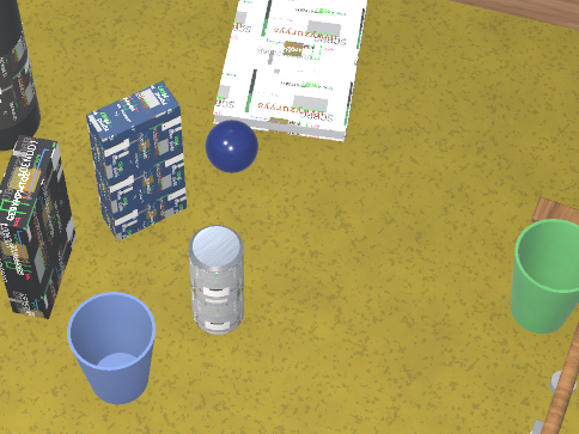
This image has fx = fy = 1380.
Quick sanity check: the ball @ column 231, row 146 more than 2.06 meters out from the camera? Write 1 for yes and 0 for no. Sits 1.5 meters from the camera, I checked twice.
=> 0
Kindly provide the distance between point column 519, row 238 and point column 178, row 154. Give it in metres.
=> Straight line: 0.36 meters.
